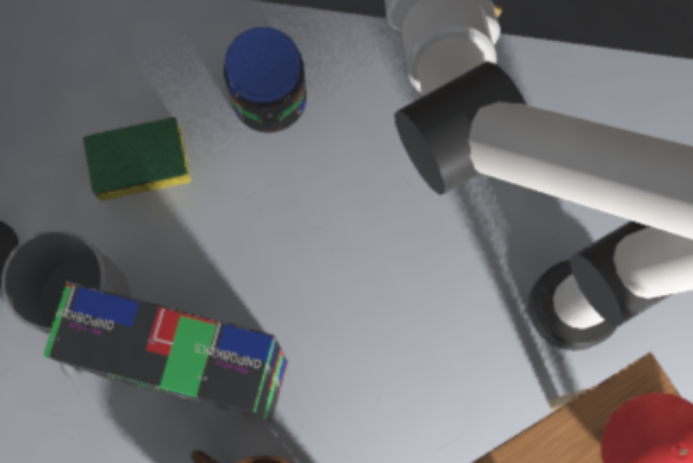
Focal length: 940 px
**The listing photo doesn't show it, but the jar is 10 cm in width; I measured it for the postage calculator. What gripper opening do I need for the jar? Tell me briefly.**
10 cm

